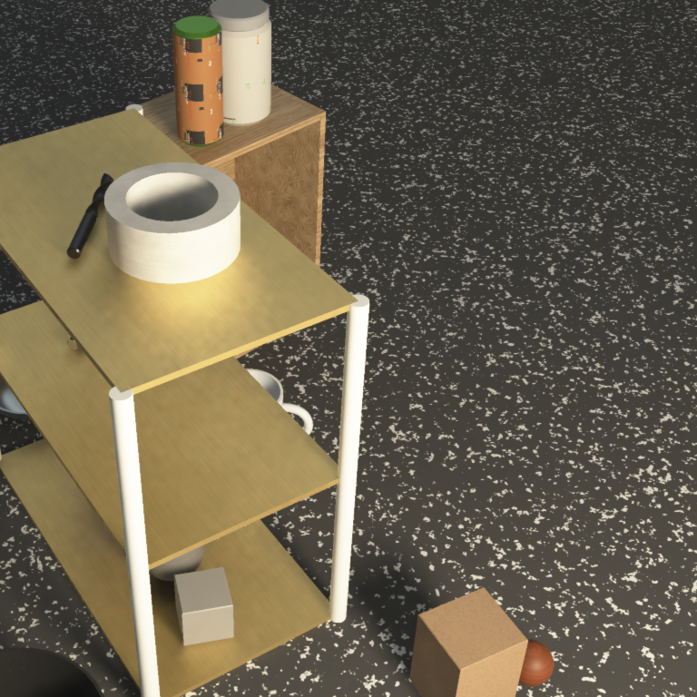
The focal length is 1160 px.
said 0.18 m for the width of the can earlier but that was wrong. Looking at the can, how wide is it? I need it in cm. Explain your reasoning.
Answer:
Depth ≈ 125.8 cm
Endpoints: (174, 82), (222, 80)
Span in the image = √((222 - 174)² + (82 - 80)²) = 48 px
True span = depth · span in the image / focal length = 125.8 · 48 / 1160 = 5.2 cm
